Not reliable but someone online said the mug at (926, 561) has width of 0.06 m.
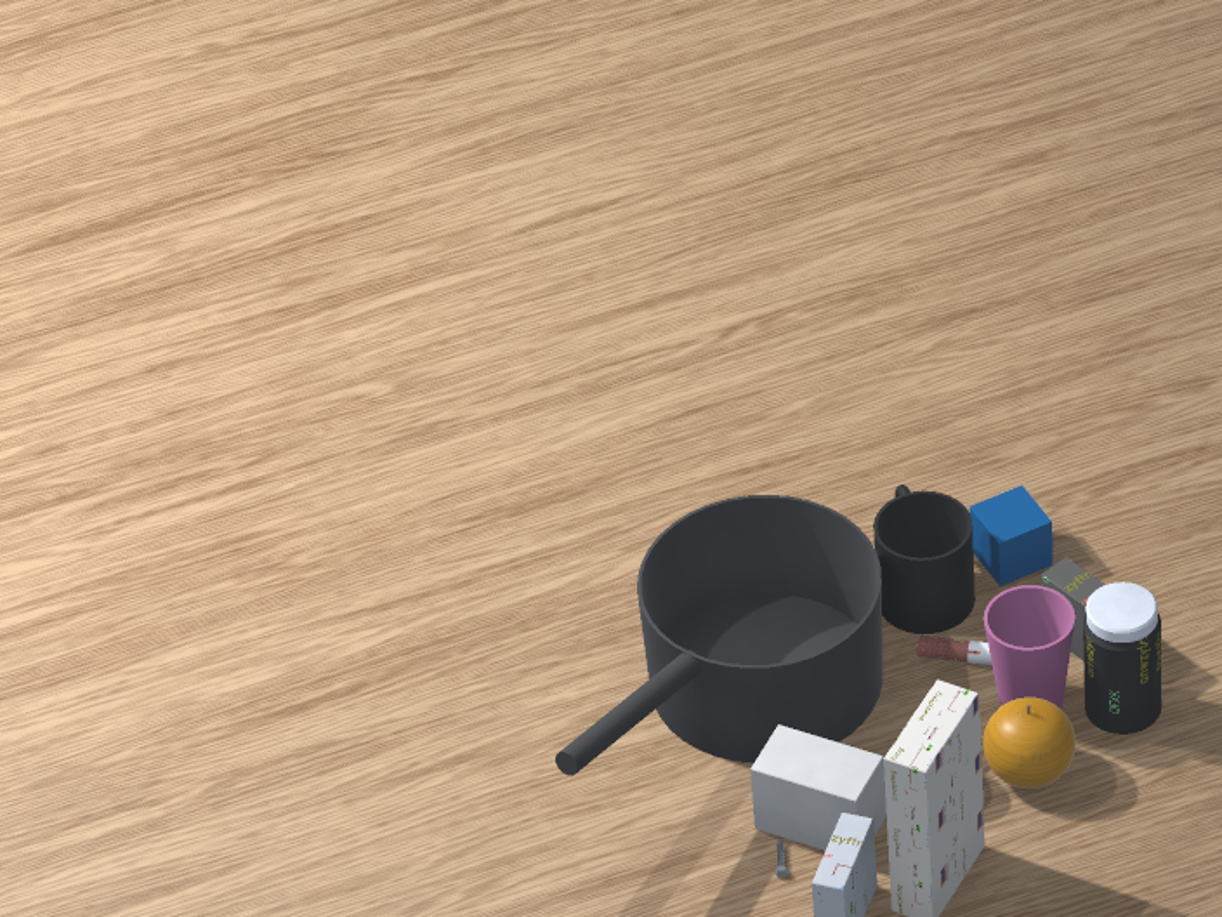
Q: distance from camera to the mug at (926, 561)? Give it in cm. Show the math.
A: Actual size ≈ 7.8 cm
Edge pixels: (880, 560), (973, 557)
Size in the image = sqrt((973 - 880)^2 + (560 - 557)^2) = 93 px
Focal length ≈ 6050 px
Depth = focal length * actual size / size in the image = 6050 * 7.8 / 93 = 507.4 cm
